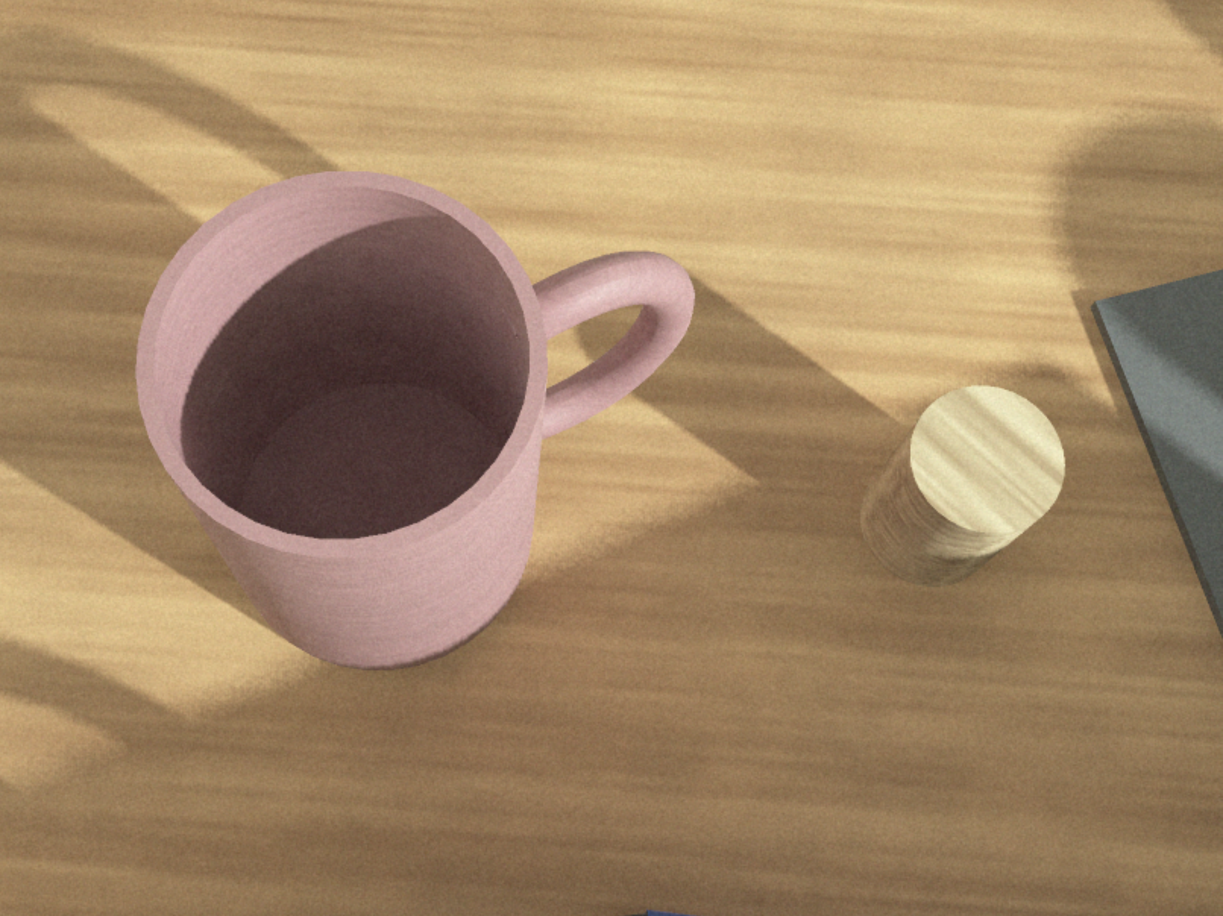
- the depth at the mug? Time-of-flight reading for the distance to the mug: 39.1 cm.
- 39.1 cm
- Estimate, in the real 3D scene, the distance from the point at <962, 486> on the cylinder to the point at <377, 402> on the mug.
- 13.1 cm
